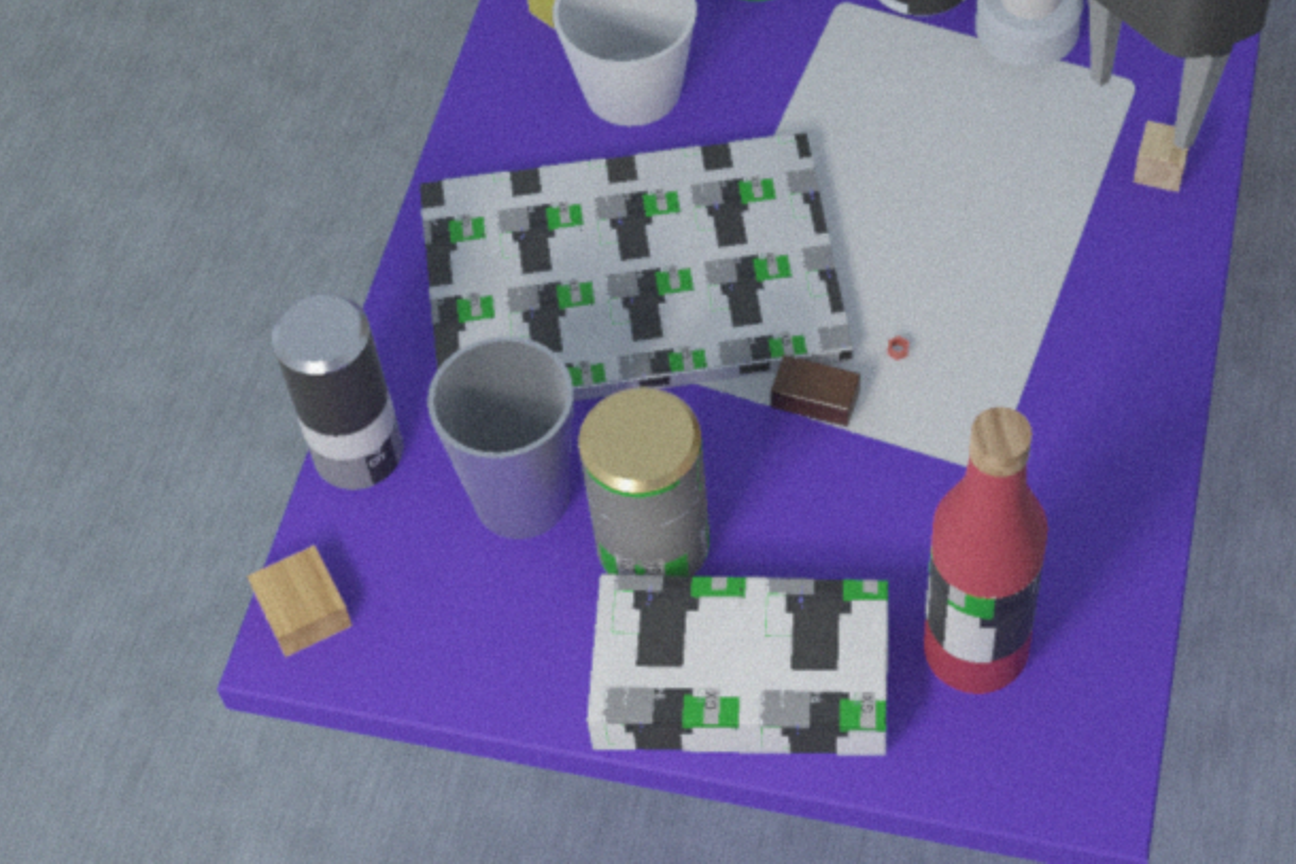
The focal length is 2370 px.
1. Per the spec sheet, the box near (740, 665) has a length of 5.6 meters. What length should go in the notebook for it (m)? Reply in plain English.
5.6 meters can't be right. It looks like about 0.16 meters.
